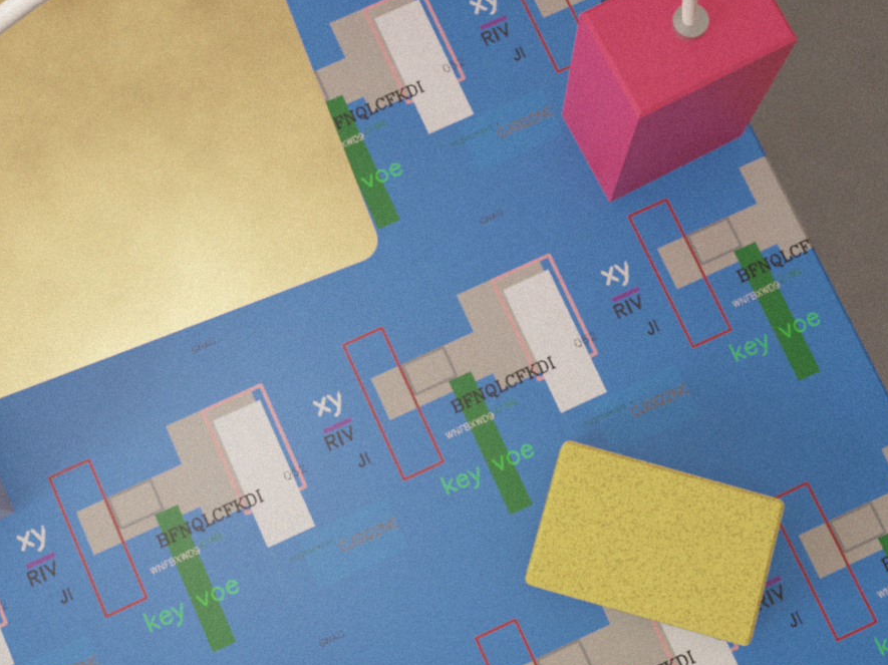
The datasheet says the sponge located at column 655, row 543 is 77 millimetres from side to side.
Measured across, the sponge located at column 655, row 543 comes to 77 millimetres.
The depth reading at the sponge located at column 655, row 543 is 745 millimetres.
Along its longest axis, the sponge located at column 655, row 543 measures 120 millimetres.
